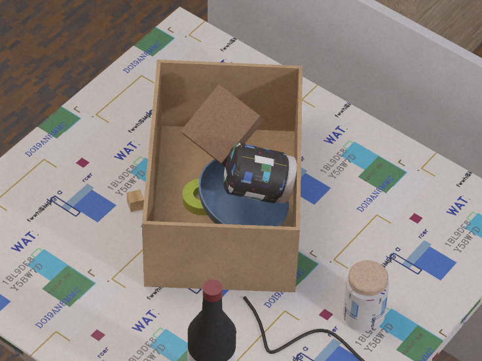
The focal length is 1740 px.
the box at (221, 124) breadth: 0.1m
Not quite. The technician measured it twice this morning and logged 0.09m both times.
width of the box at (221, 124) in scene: 0.09m
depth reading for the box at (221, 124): 2.65m
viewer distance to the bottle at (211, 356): 2.37m
